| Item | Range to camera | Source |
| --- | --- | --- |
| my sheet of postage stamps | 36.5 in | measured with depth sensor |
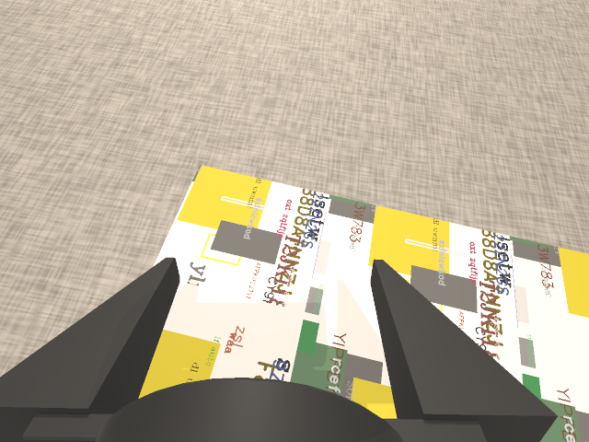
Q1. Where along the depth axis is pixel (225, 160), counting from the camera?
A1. 10 in

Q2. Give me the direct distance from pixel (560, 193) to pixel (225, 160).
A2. 9.6 in

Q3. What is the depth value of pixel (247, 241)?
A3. 8.8 in

